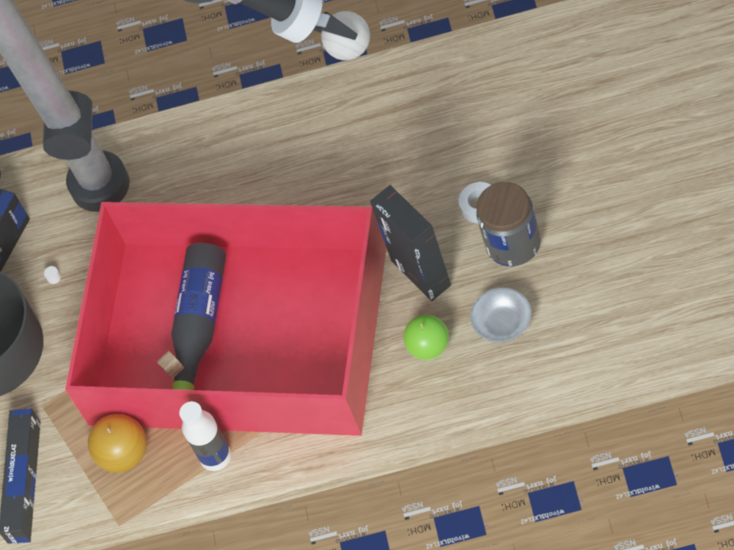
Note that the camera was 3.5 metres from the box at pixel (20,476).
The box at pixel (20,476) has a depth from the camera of 3.5 metres.
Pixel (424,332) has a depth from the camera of 3.48 metres.
